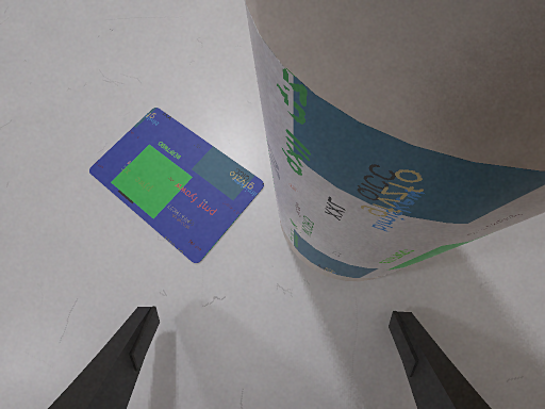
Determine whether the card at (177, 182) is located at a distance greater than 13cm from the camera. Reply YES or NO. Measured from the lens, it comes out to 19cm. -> YES
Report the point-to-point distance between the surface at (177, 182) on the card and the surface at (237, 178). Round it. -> ~4cm
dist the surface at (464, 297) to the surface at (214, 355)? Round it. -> ~14cm
